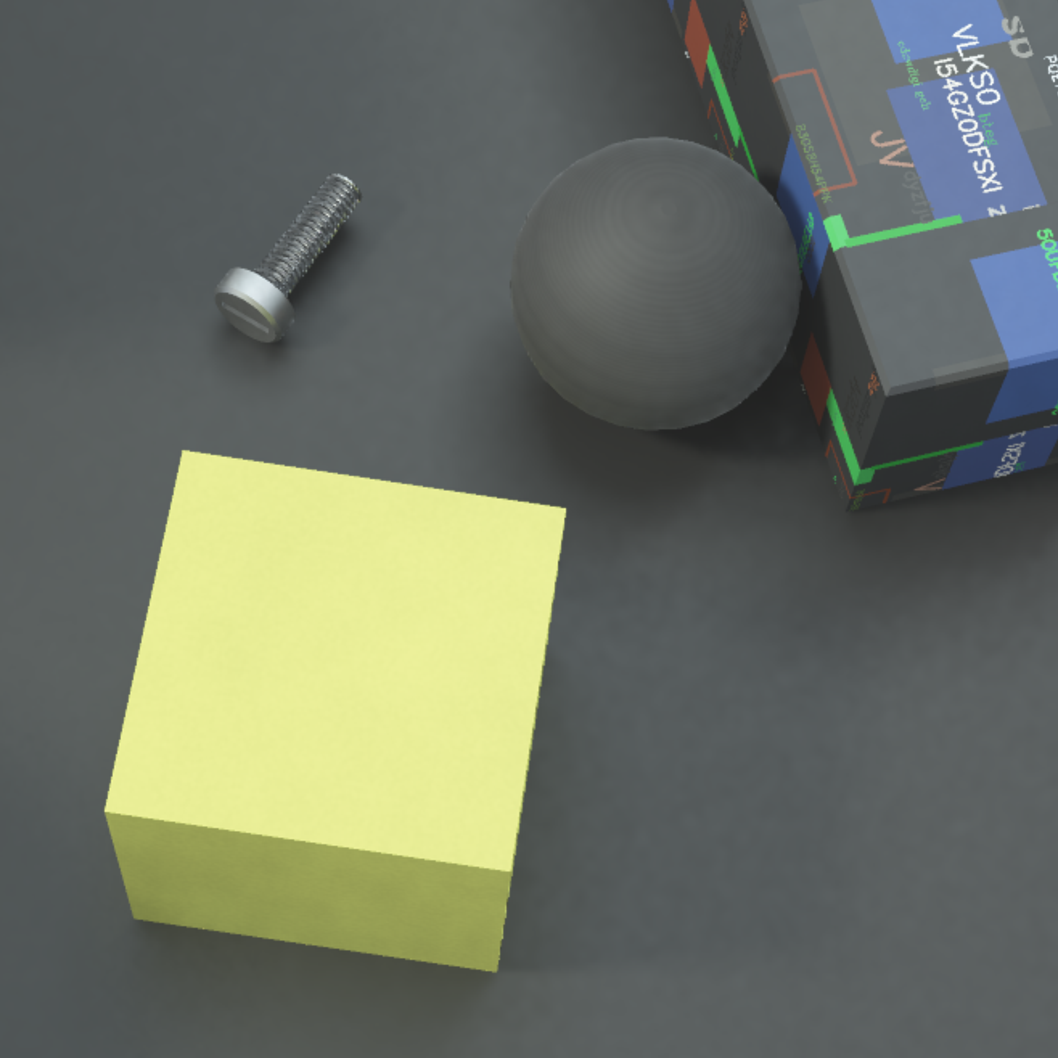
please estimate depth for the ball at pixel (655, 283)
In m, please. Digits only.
0.366

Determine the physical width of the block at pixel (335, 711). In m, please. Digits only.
0.047

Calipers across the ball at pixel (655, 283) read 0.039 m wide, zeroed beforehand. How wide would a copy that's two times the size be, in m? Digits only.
0.078

